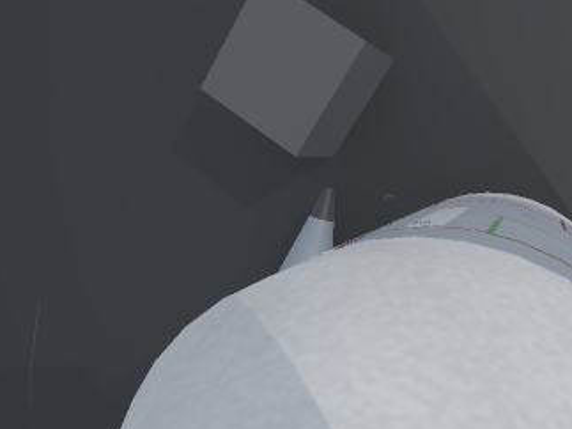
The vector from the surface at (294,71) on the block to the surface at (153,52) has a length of 51 mm.
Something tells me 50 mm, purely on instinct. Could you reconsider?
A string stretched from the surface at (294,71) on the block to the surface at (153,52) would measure 51 mm.
